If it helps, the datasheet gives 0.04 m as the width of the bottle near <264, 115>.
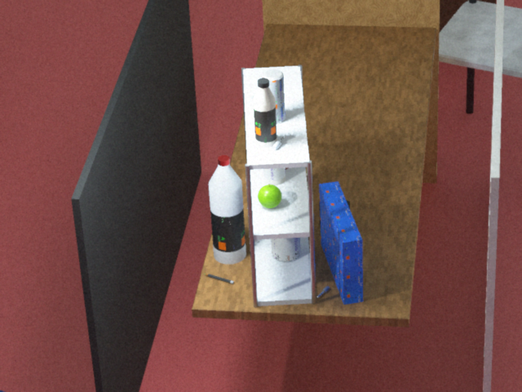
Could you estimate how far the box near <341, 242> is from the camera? 3.34 m.
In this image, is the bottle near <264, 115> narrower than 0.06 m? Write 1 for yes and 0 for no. 1
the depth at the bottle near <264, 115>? 3.23 m.
